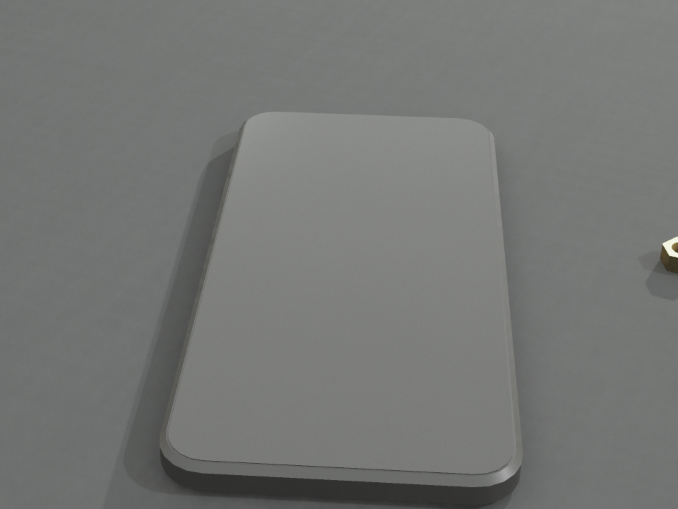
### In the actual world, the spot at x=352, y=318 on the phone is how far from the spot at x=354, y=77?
Approx. 14.7 cm

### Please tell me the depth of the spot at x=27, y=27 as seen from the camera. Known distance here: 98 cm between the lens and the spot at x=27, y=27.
98 cm

